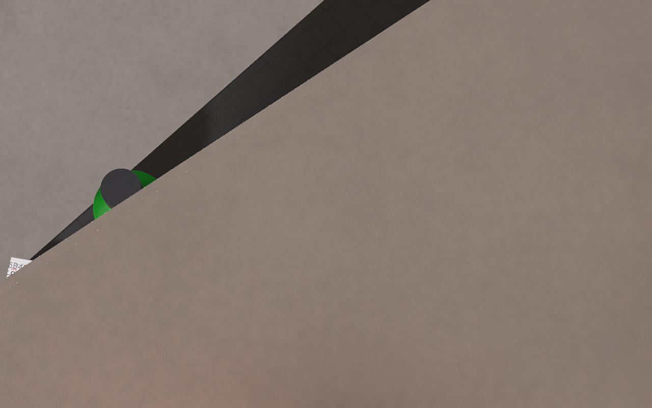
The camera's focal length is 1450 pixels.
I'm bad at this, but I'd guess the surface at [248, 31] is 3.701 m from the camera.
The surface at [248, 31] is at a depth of 2.023 m.
